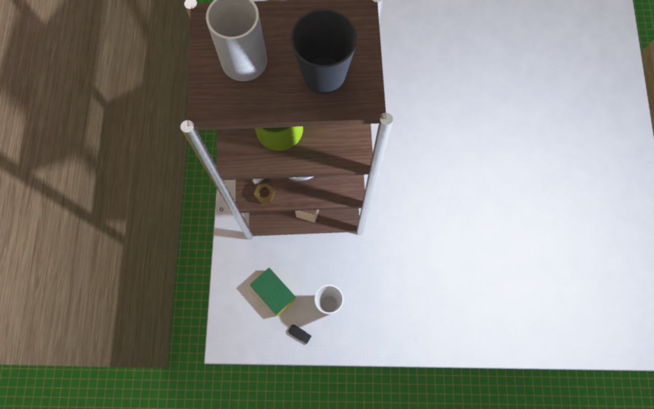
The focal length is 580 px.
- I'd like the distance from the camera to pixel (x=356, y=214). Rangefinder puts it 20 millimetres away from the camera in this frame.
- Roughly 1478 millimetres. The 20 millimetres figure must have the wrong number or unit.
